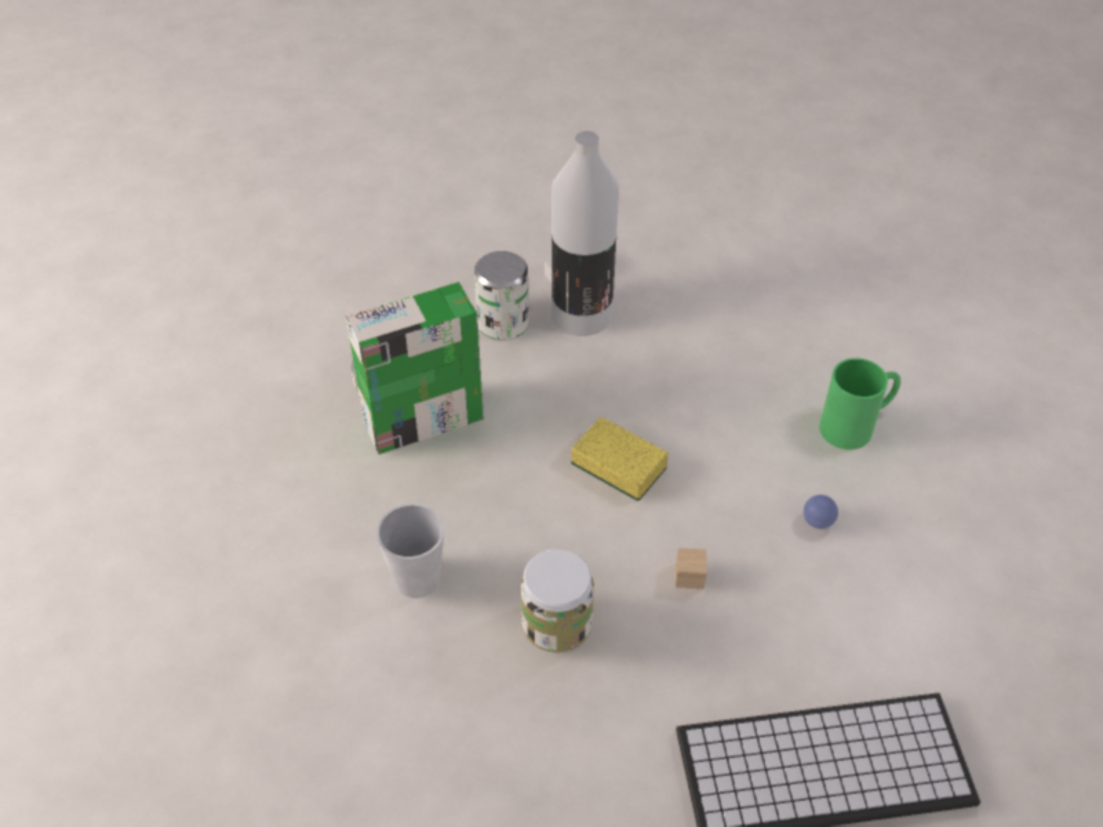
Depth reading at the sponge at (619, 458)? Approx. 1.61 meters.
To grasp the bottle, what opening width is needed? Approx. 0.08 meters.
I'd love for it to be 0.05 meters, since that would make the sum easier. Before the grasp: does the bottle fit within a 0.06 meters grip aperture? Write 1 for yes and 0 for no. 0
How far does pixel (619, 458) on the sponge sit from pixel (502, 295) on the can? Approx. 0.29 meters.
